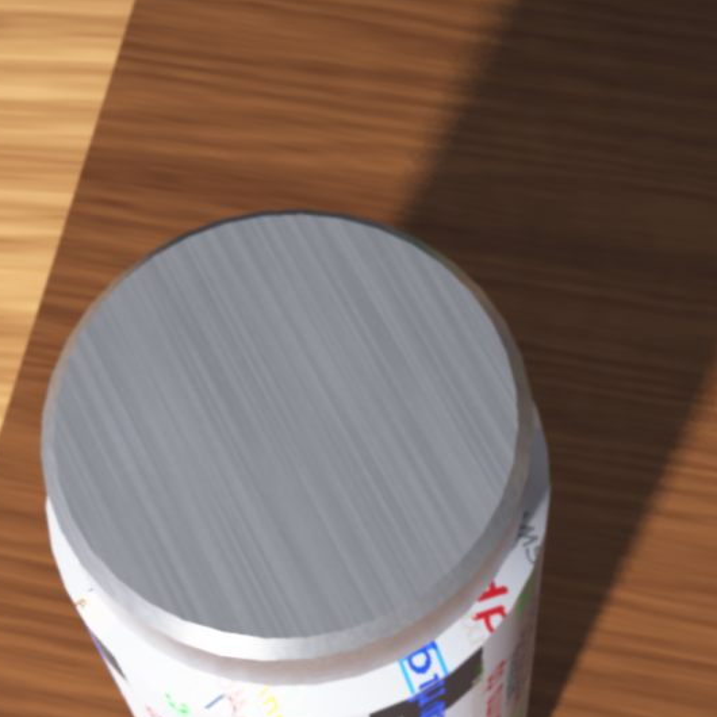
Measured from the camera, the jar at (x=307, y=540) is 24.4 cm away.
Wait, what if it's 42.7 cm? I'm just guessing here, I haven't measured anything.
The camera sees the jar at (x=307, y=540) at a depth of 24.4 cm.
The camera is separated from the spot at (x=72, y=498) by 24.8 cm.
